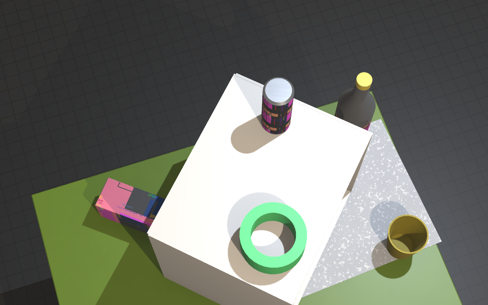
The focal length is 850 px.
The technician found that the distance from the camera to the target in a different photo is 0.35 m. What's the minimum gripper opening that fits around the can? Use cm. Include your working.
Distance from the camera ~ 143.3 cm
Opposite edges: (261, 104), (292, 107)
Size in pixels = sqrt((292 - 261)**2 + (107 - 104)**2) = 31 px
Physical size = distance from the camera * size in pixels / focal length = 143.3 * 31 / 850 = 5.2 cm
